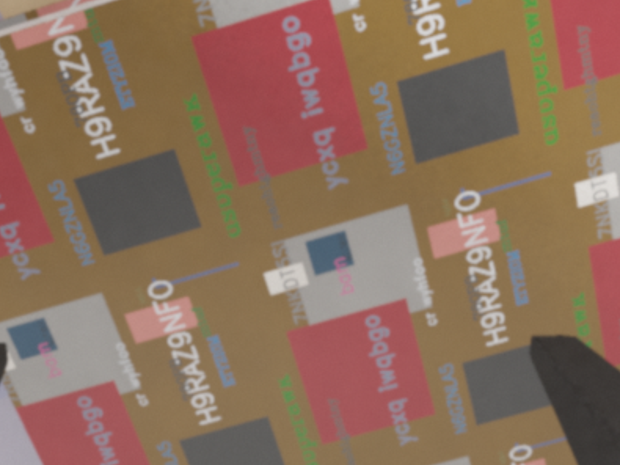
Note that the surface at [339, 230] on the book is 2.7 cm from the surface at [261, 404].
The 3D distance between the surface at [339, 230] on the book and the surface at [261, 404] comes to 2.7 cm.
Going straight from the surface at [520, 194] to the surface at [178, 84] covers 4.4 cm.
